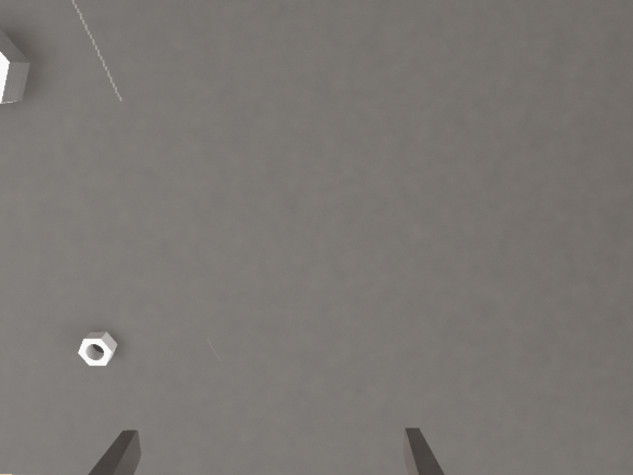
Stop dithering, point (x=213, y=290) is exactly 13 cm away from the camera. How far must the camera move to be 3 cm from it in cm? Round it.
10
